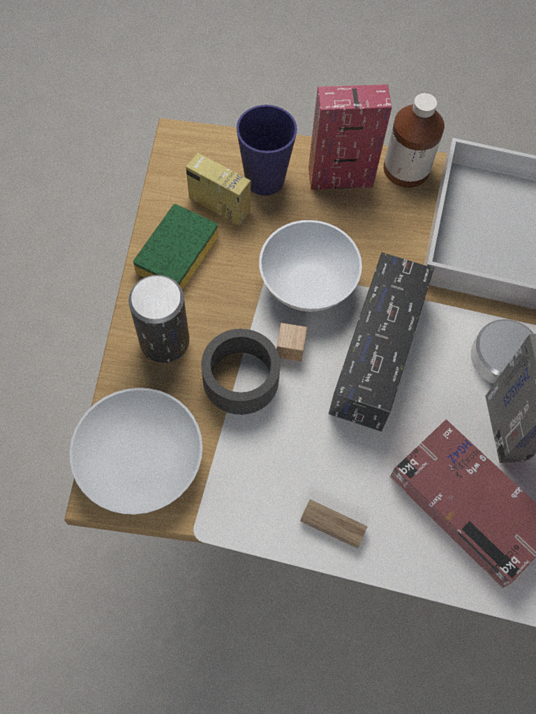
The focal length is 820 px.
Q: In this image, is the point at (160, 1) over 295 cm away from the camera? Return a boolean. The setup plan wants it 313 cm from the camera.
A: false
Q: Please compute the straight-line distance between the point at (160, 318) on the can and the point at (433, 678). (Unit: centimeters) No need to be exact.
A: Around 105 cm.
